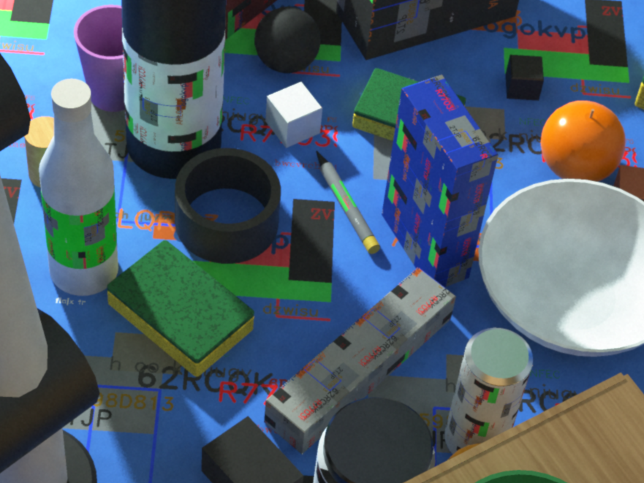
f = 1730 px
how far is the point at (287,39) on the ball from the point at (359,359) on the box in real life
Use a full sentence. Measured point to point, the point at (359,359) on the box and the point at (287,39) on the ball are 0.35m apart.
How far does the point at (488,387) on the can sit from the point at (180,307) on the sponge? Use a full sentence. Measured point to point, the point at (180,307) on the sponge and the point at (488,387) on the can are 0.29m apart.
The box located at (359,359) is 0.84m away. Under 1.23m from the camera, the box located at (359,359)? Yes
